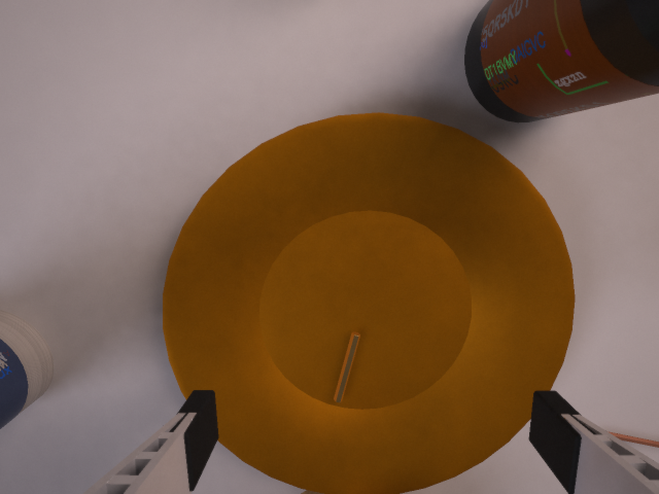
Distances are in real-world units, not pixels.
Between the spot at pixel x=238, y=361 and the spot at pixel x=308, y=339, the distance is 3.3cm.
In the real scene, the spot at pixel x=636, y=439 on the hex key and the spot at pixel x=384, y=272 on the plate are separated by 16.2cm, point to point.
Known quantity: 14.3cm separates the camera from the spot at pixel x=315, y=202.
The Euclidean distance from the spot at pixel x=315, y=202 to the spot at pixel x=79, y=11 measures 11.7cm.
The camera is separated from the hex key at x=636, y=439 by 17.8cm.
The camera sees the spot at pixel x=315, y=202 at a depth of 14.3cm.
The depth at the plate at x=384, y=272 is 15.4cm.
